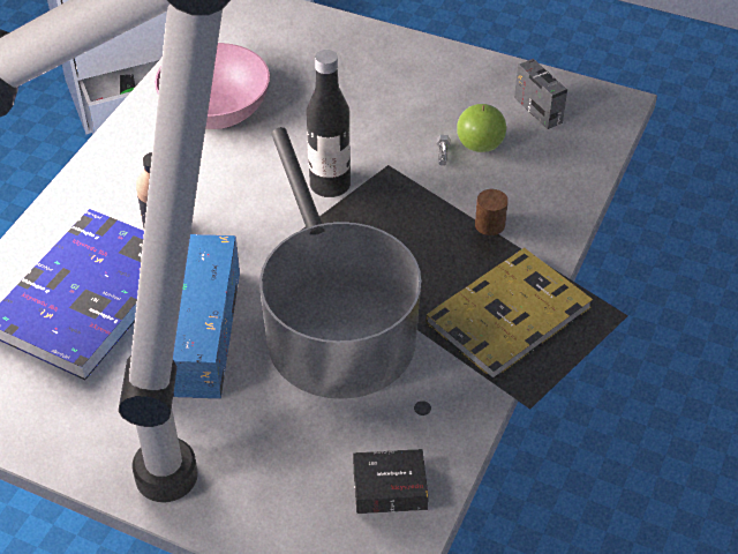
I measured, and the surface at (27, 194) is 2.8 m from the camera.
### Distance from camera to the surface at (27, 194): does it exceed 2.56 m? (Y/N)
Y

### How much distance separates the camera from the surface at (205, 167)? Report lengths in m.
1.85

